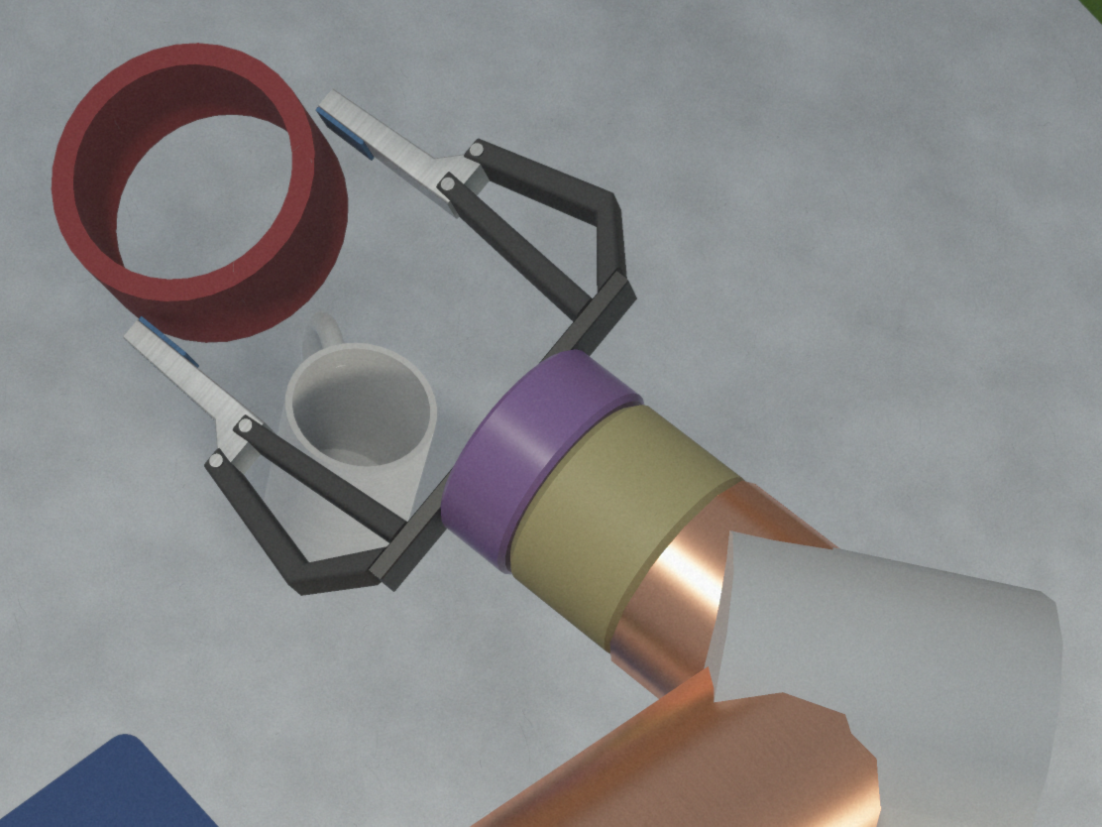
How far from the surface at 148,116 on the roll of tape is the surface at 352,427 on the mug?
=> 349 millimetres
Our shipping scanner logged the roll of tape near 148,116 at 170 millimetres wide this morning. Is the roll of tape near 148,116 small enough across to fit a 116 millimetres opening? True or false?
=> false
